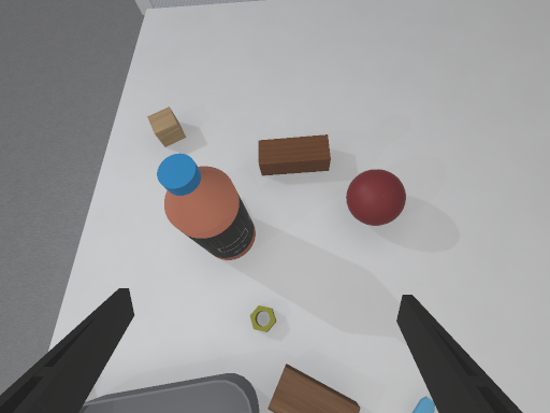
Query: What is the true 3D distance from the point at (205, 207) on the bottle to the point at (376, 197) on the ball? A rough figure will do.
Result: Approximately 18 centimeters.
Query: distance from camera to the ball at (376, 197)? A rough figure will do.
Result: It's about 31 centimeters away.
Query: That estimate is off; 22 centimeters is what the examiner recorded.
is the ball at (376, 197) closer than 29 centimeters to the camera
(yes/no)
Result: Yes
